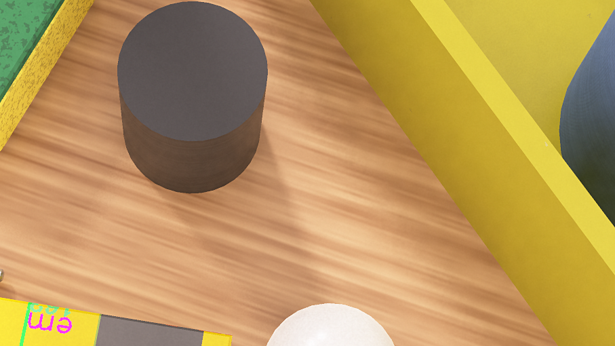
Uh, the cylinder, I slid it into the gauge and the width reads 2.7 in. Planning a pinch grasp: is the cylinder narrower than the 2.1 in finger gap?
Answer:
No.
